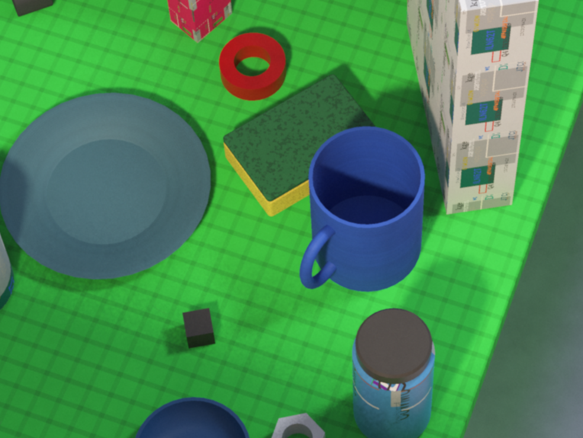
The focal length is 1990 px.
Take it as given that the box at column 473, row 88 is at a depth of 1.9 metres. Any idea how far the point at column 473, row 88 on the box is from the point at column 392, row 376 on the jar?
0.3 metres.
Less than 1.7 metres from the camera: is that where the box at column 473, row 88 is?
No.
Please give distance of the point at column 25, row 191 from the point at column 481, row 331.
0.5 metres.
